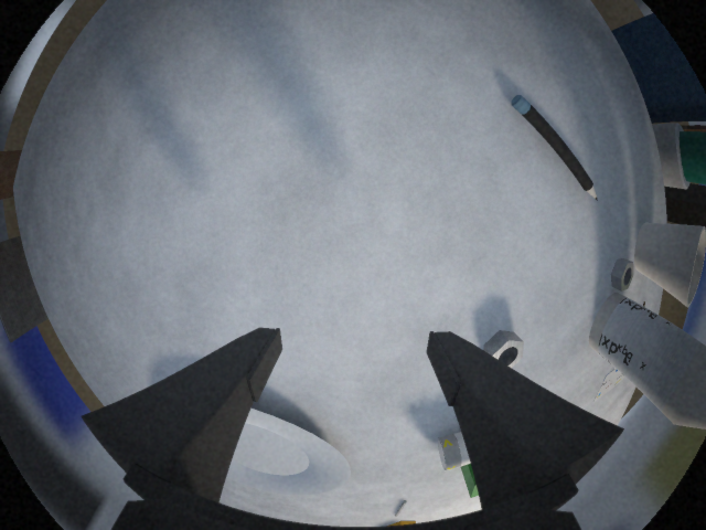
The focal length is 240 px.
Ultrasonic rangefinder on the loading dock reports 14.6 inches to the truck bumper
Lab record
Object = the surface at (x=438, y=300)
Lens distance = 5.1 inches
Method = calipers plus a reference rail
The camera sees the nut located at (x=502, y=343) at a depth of 4.9 inches.
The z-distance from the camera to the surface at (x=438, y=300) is 5.1 inches.
